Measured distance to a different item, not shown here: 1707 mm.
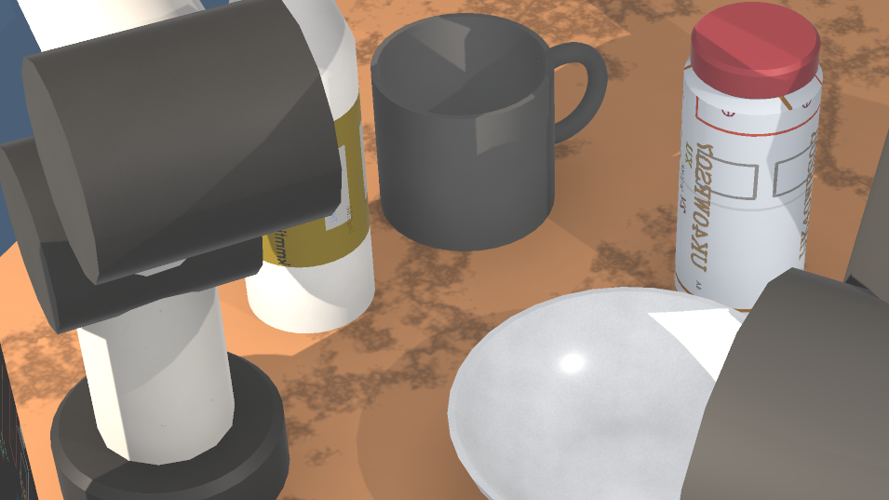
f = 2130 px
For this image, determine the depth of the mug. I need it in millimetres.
approximately 992 mm
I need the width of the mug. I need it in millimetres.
approximately 92 mm
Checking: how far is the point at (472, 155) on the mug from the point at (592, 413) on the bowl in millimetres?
approximately 140 mm
